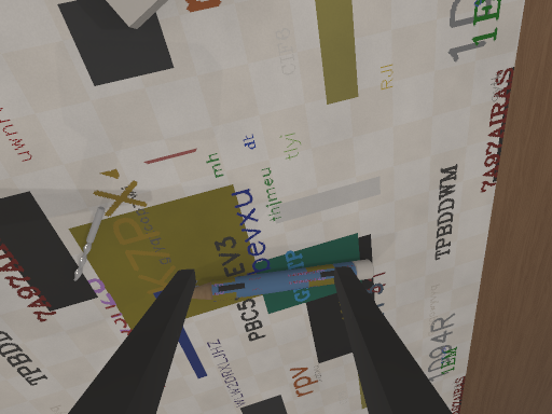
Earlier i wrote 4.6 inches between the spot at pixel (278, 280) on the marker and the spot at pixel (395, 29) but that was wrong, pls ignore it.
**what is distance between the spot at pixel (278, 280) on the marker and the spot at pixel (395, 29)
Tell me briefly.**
About 6.6 inches, straight-line.

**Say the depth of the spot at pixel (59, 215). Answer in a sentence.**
It's about 7 inches away.

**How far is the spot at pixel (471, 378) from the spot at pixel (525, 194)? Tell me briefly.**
Estimated: 50 inches.

